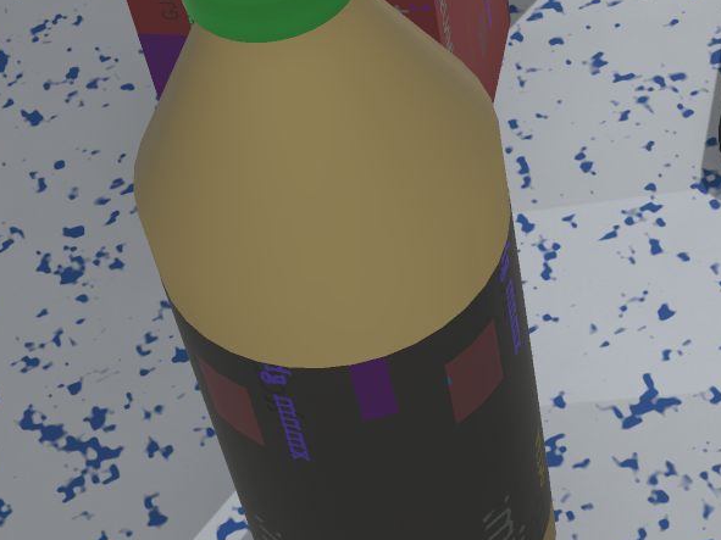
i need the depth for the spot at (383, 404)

0.39m

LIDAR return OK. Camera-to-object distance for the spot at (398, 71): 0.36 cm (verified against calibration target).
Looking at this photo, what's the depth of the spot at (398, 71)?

That 0.36 cm doesn't fit this picture. I'd estimate 0.36m.

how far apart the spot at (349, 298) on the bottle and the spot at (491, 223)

0.031m

